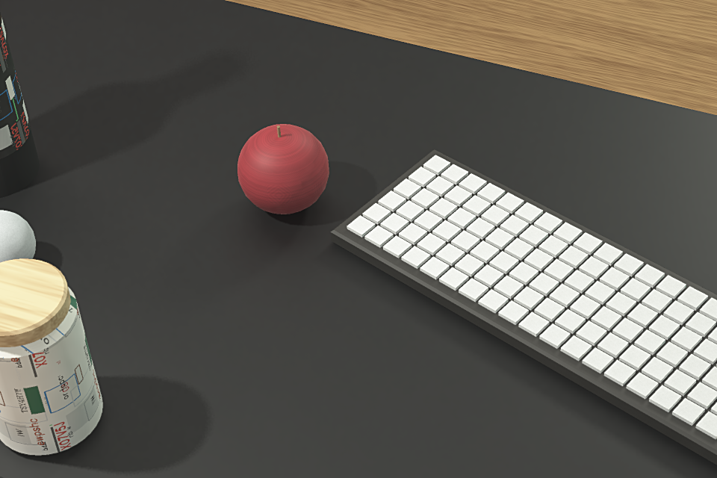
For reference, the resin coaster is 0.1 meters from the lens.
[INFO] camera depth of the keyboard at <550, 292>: 1.13 meters
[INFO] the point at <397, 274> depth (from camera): 1.16 meters
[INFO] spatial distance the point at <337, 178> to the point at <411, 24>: 1.7 meters
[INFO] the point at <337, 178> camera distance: 1.26 meters
